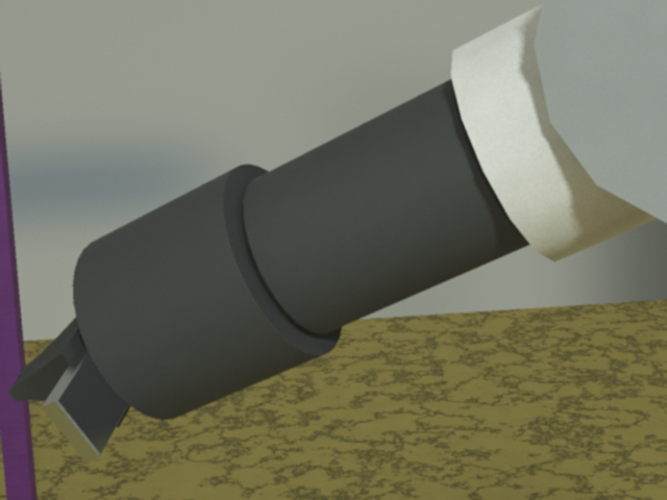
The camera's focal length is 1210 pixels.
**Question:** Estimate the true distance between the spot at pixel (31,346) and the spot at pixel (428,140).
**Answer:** 414.6 centimeters

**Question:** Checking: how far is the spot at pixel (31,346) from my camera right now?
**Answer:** 429.8 centimeters

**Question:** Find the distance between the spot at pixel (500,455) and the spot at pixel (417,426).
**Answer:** 31.2 centimeters

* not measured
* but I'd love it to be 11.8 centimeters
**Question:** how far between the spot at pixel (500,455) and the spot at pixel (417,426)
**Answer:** 31.2 centimeters

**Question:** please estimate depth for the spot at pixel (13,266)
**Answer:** 255.9 centimeters

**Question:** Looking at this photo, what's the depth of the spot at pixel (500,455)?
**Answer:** 308.1 centimeters

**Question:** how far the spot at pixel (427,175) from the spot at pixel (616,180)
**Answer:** 5.3 centimeters

